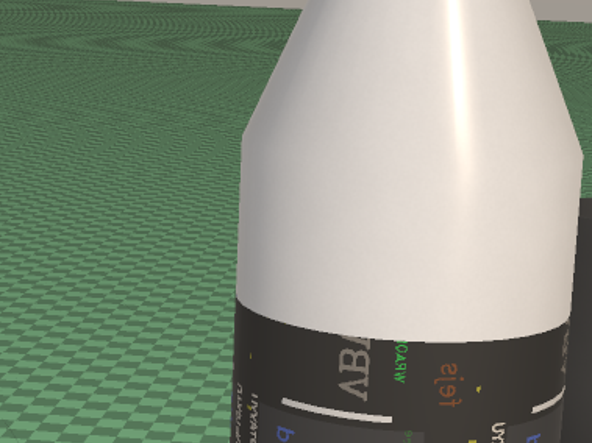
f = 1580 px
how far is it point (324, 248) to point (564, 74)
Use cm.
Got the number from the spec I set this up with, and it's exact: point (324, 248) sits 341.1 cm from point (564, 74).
341.1 cm.
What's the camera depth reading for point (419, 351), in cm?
42.2 cm.
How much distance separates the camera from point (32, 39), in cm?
411.7 cm.
